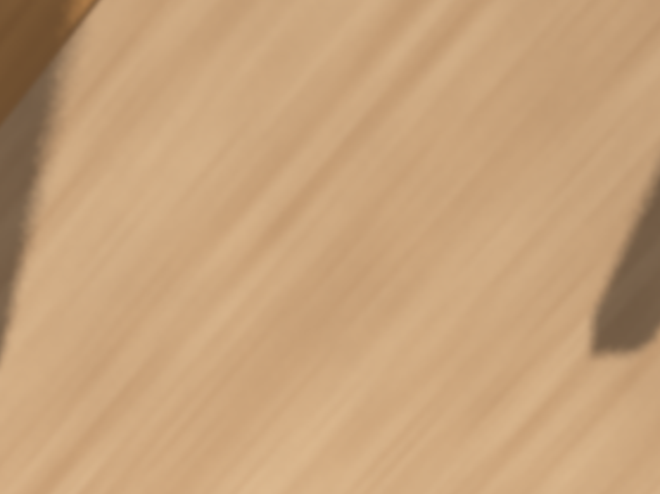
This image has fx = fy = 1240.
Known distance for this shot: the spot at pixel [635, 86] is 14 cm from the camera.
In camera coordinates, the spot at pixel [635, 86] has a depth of 14 cm.
